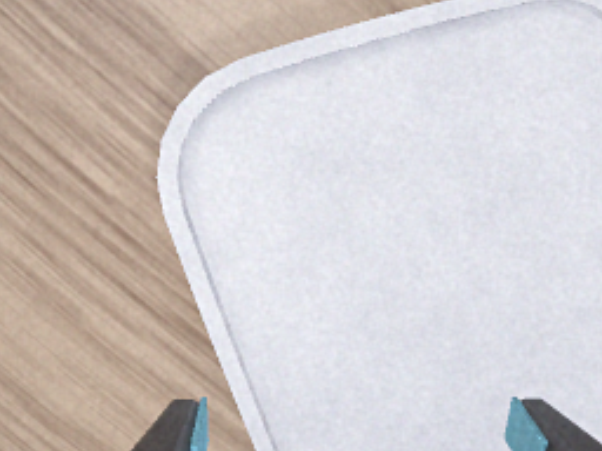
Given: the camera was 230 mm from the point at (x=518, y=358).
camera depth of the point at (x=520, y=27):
202 mm
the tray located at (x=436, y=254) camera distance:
220 mm
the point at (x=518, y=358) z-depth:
230 mm
